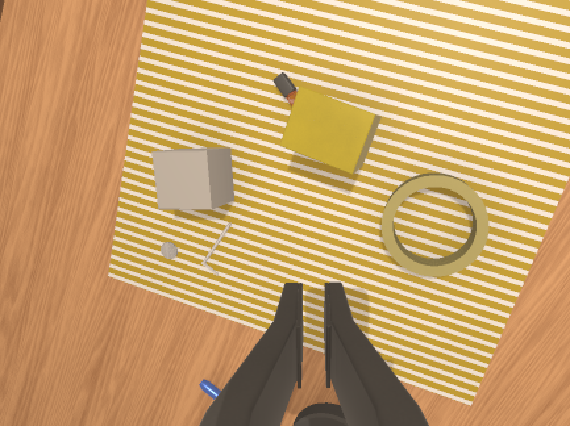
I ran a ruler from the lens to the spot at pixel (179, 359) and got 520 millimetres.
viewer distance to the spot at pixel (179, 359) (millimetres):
520
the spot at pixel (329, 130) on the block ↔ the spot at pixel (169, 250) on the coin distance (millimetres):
253
